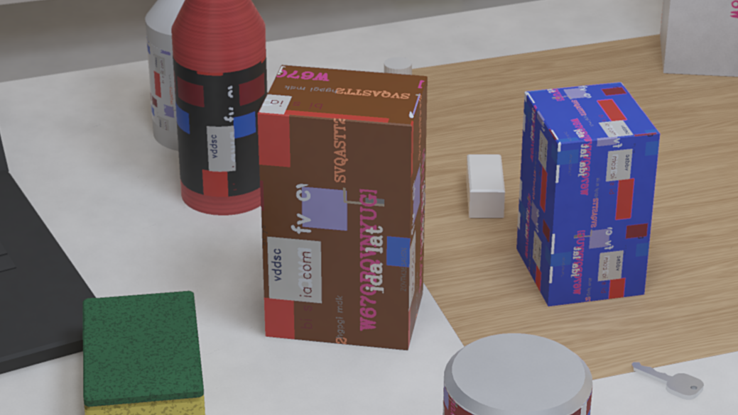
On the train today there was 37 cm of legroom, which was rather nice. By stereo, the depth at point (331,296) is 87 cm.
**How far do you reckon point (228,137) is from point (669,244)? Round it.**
about 25 cm

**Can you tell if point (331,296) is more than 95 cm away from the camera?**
nope

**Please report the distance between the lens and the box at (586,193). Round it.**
about 88 cm

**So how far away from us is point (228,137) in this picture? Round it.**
about 97 cm

